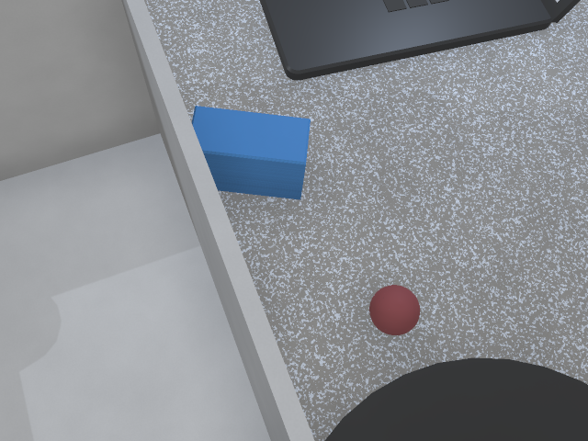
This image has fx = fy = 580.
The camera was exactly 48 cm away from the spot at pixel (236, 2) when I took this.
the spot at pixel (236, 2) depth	48 cm.
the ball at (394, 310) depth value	34.9 cm.
